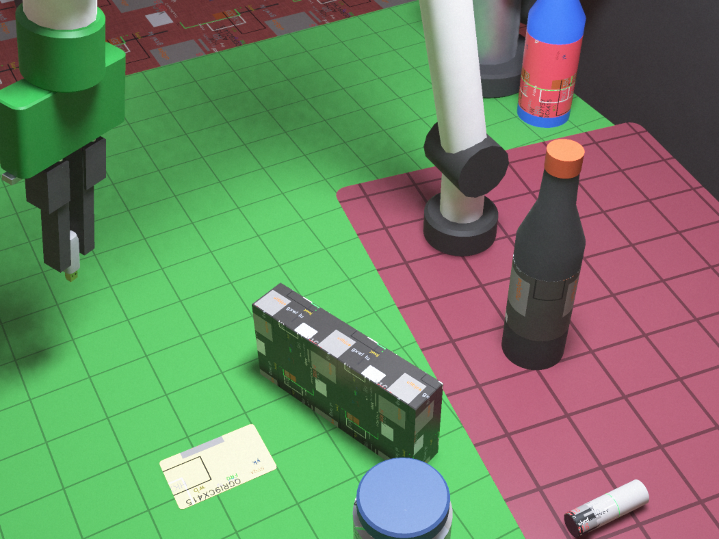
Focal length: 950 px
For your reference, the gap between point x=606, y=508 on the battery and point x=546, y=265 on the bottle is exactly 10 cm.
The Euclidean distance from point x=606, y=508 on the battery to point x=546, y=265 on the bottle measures 10 cm.
